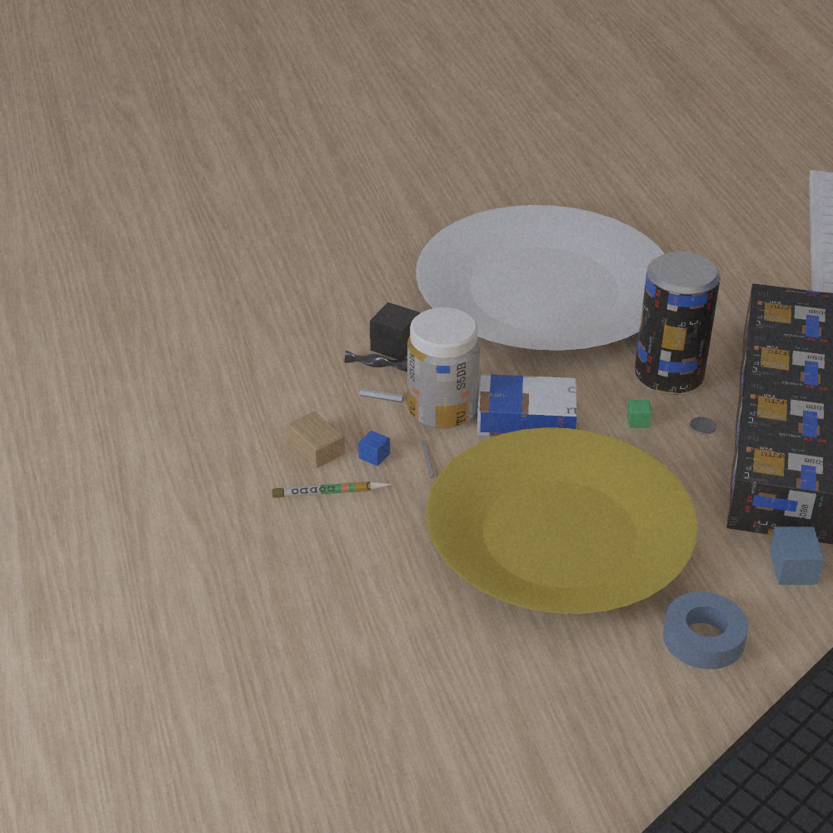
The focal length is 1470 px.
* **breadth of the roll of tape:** 6 centimeters
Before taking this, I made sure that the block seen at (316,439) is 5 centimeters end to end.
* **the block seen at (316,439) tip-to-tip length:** 5 centimeters
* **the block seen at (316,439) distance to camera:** 128 centimeters
